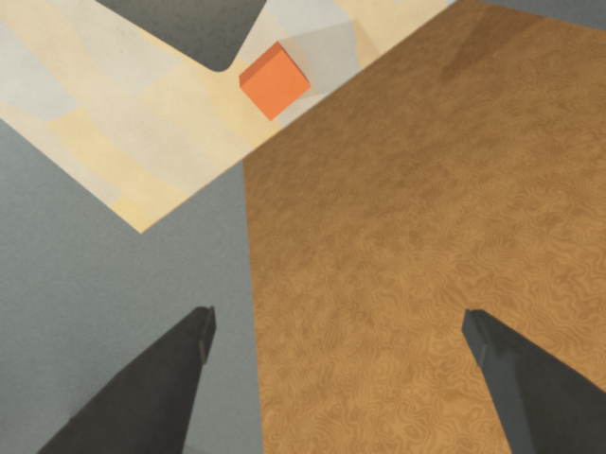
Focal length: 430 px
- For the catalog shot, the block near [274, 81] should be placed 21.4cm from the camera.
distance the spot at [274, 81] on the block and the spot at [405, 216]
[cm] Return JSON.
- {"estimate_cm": 25.3}
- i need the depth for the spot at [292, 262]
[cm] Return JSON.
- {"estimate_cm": 58.3}
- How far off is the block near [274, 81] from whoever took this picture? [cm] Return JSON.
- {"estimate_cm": 32.5}
